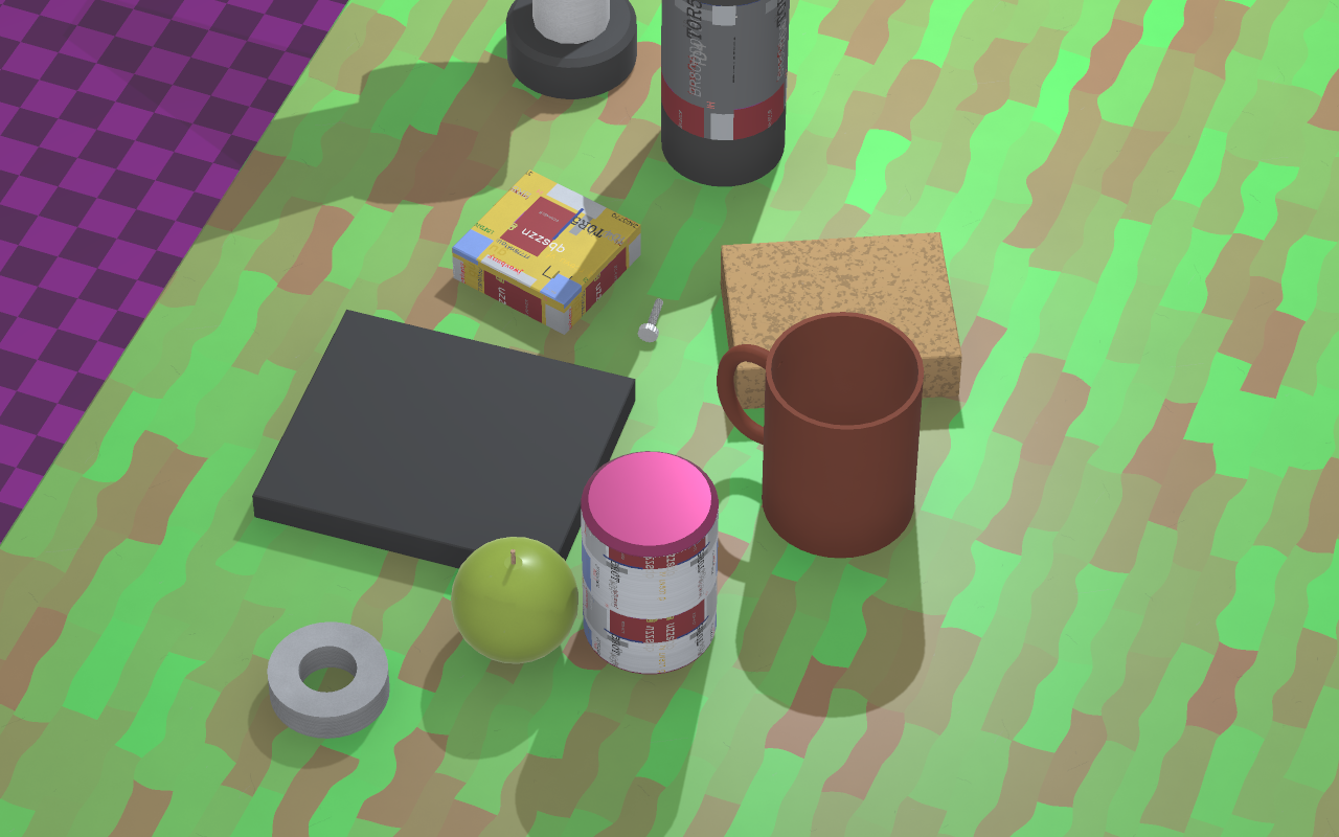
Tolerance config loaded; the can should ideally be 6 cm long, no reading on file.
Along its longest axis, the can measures 13 cm.
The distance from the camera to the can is 226 cm.
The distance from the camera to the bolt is 249 cm.
